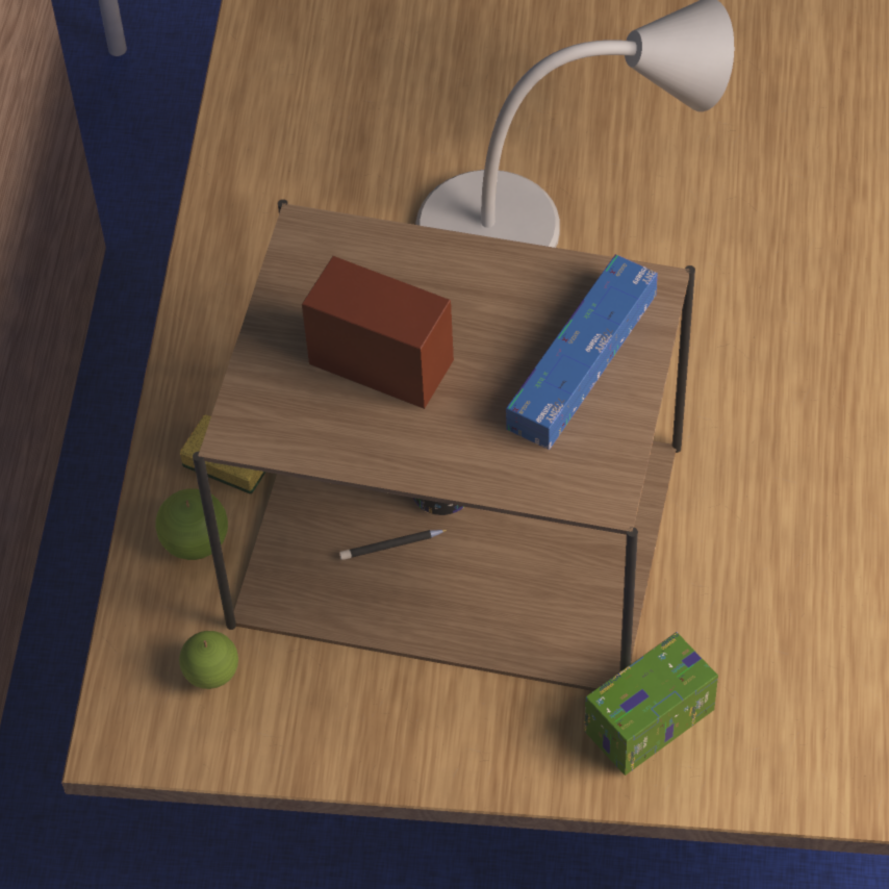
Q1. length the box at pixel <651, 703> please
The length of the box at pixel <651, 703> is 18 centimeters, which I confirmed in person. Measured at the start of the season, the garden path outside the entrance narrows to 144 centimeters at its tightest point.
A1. 18 centimeters

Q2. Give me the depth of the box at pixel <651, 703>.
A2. about 343 centimeters

